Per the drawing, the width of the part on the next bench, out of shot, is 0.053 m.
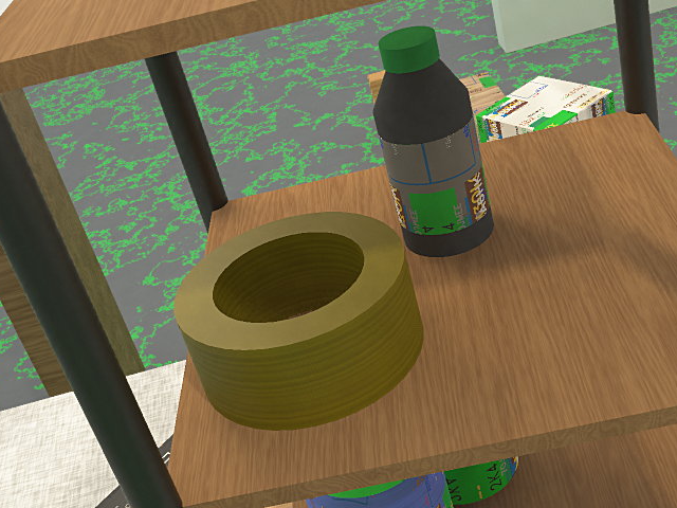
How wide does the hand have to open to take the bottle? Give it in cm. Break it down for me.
Depth ≈ 54.1 cm
Edges: (382, 151), (476, 132)
Apparent size = √((476 − 382)² + (151 − 132)²) = 96 px
Focal length ≈ 1020 px
Physical size = depth × apparent size / focal length = 54.1 × 96 / 1020 = 5.1 cm
